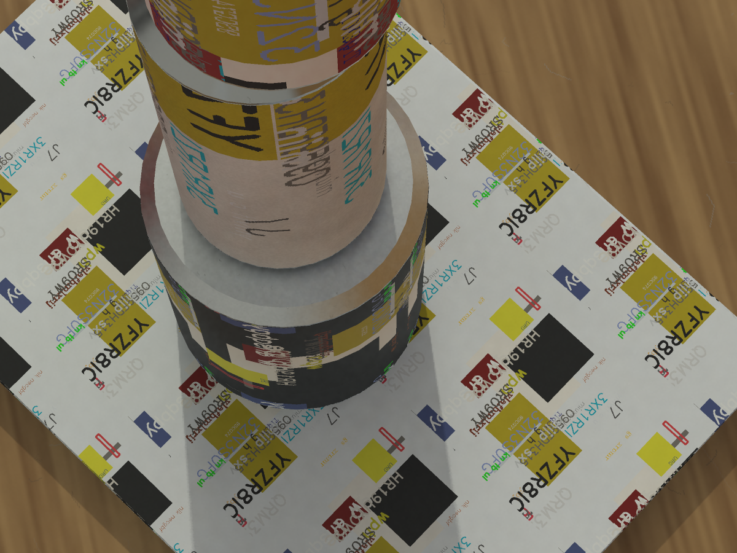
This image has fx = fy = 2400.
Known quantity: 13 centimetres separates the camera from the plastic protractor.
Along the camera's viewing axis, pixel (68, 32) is 73.9 centimetres out.
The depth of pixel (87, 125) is 73.1 centimetres.
